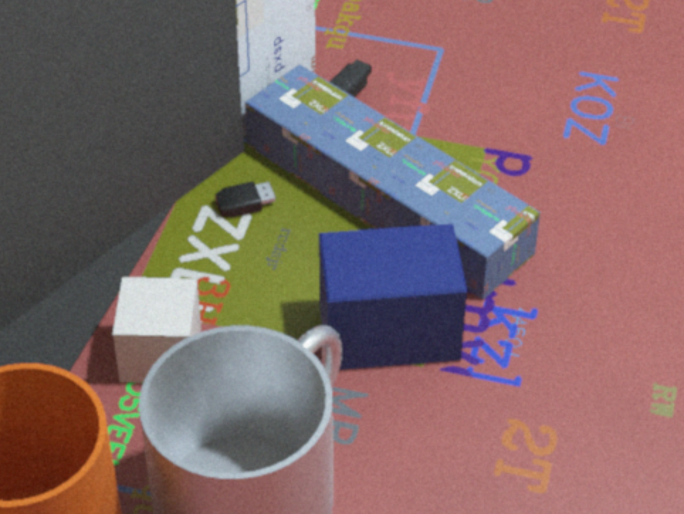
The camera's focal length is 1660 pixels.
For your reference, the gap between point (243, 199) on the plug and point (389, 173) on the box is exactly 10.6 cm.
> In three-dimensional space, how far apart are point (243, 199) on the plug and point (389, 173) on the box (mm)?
106 millimeters
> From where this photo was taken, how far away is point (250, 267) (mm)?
1132 millimeters
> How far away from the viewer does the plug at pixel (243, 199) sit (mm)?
1159 millimeters
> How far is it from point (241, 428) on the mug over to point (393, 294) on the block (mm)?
124 millimeters
